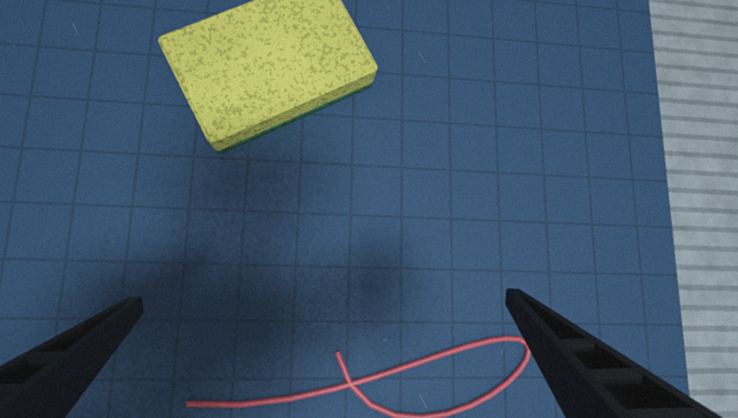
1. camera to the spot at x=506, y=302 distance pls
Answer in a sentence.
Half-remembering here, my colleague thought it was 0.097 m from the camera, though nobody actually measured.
The distance from the camera to the spot at x=506, y=302 is 0.115 m.
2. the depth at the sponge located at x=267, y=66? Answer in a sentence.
The scene depth at the sponge located at x=267, y=66 is 0.245 m.
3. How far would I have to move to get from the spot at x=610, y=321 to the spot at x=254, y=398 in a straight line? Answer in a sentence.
Between the spot at x=610, y=321 and the spot at x=254, y=398, the distance is 0.212 m.
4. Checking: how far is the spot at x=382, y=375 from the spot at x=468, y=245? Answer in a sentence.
The segment joining the spot at x=382, y=375 and the spot at x=468, y=245 has a length of 0.09 m.
